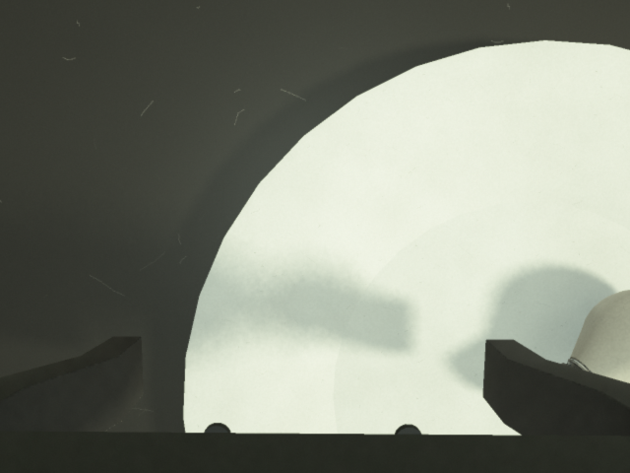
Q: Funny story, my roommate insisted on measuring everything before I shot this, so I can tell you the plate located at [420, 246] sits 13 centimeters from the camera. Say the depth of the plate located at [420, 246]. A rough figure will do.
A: 13 centimeters.
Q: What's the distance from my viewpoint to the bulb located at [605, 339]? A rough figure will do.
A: 11 centimeters.
